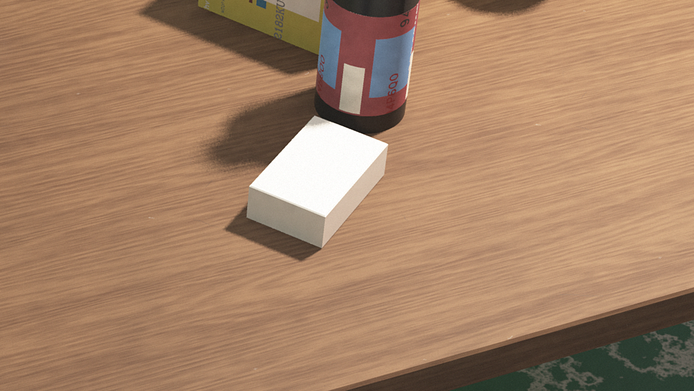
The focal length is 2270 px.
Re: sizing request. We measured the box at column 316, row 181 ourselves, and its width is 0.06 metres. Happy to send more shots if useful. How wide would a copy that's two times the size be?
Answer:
0.12 metres
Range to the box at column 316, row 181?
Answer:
1.44 metres
